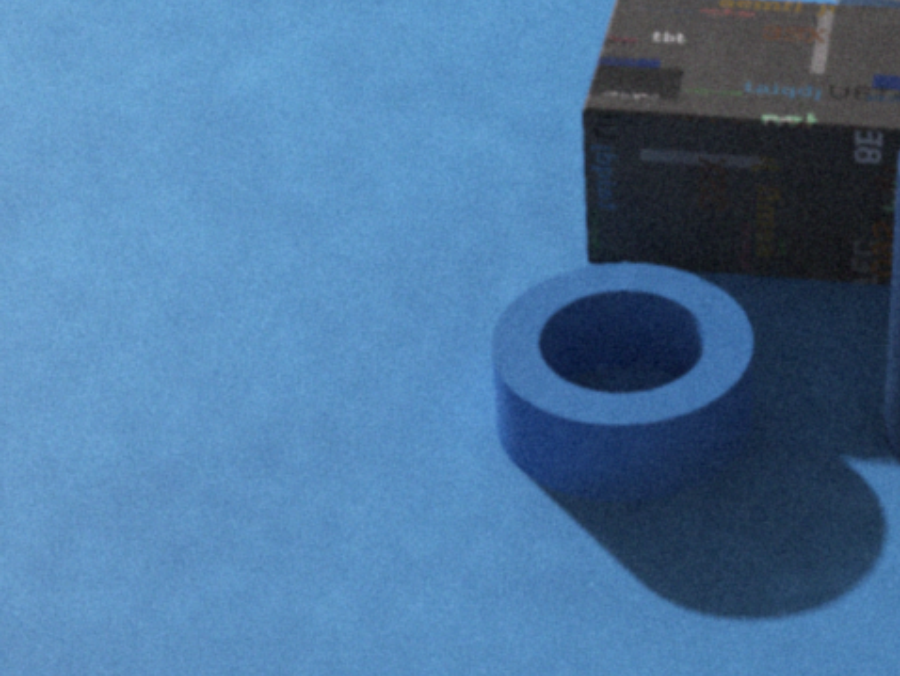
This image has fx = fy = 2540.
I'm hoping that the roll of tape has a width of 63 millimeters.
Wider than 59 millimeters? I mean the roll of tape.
no
